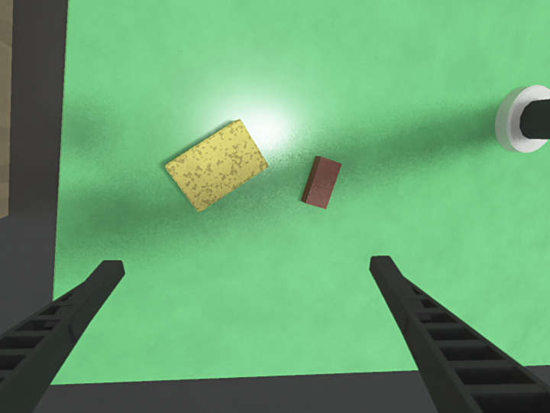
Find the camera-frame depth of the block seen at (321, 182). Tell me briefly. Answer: Roughly 360 mm.
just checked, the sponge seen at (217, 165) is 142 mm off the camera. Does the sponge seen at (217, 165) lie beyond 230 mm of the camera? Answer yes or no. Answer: no
